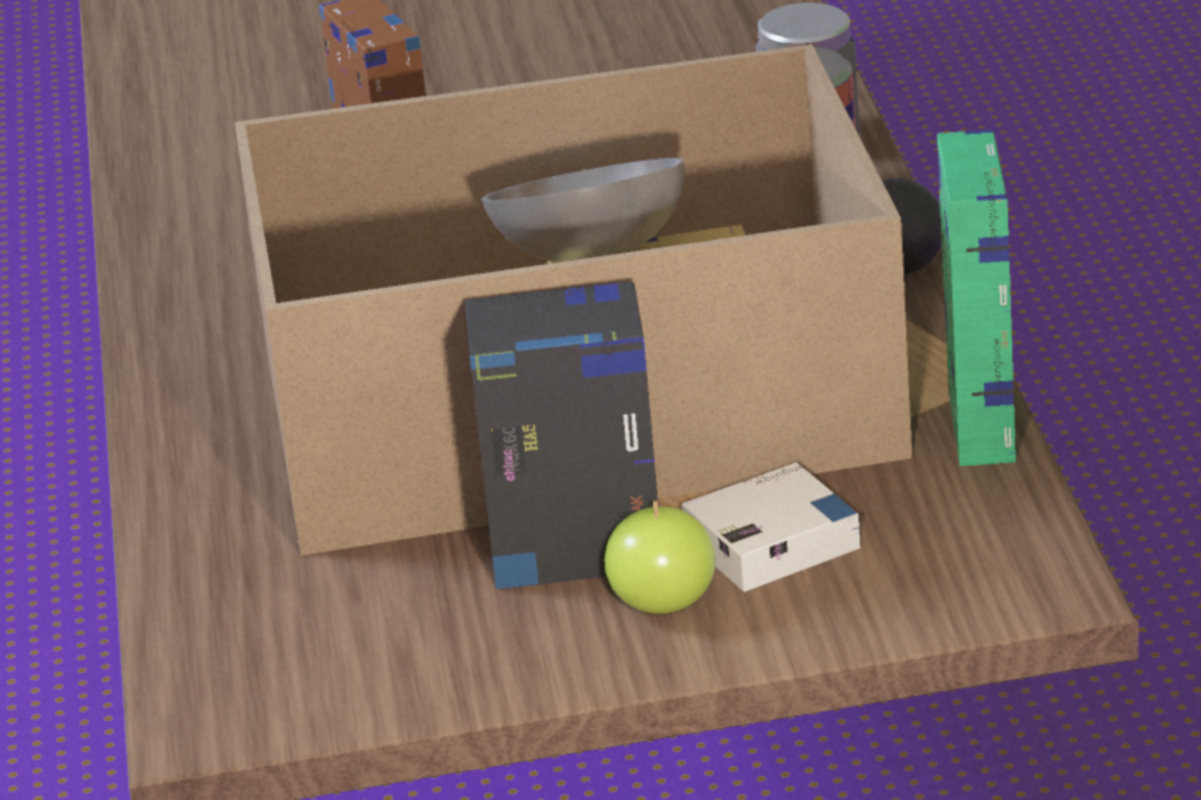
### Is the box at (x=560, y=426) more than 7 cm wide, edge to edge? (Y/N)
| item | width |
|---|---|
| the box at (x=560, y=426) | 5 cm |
N.

